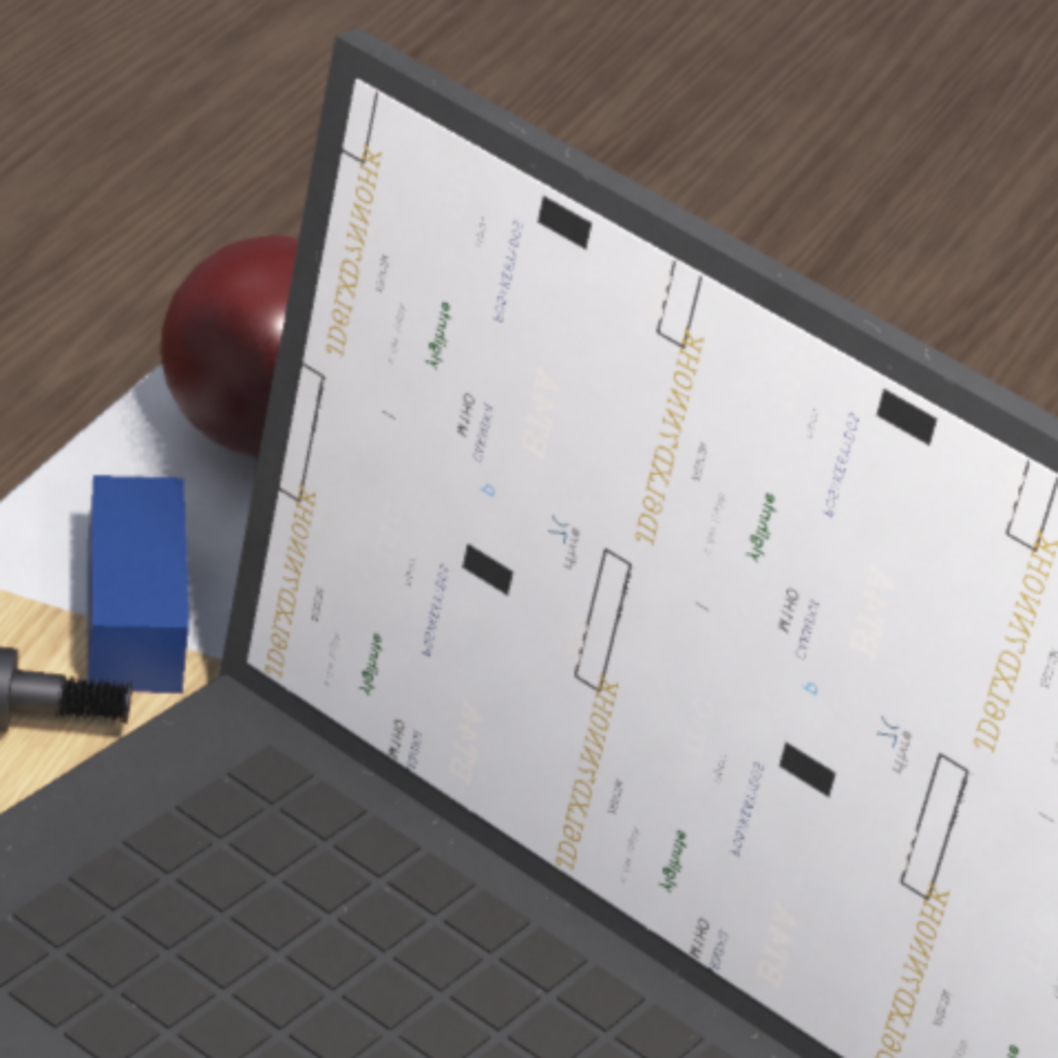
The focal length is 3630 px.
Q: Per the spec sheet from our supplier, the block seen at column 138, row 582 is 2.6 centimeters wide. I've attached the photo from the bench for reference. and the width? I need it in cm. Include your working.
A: Actual size = 2.6 cm (your figure)
So the width is 2.6 cm.
